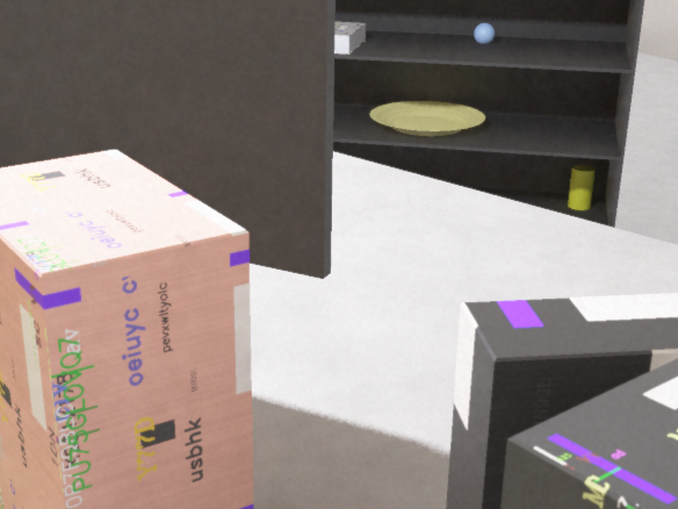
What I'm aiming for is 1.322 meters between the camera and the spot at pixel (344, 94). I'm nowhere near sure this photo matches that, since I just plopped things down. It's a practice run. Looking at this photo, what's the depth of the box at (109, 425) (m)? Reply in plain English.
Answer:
Approximately 0.319 meters.
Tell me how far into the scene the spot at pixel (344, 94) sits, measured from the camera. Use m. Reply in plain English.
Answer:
It's roughly 2.334 meters from the lens.
